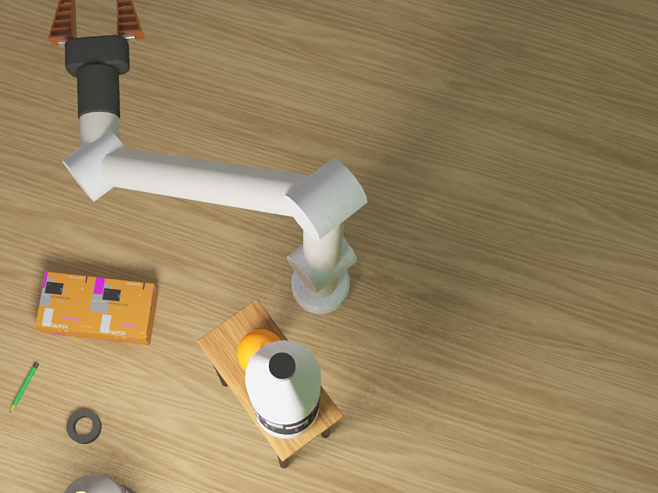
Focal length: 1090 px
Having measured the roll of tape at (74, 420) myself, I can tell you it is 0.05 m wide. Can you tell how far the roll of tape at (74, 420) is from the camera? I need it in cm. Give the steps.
Real span ≈ 5.0 cm (given)
Edge pixels: (71, 438), (96, 414)
Apparent span = √((96 − 71)² + (438 − 414)²) = 35 px
Depth = focal length × real span ÷ apparent span = 1090 × 5.0 ÷ 35 = 155.7 cm
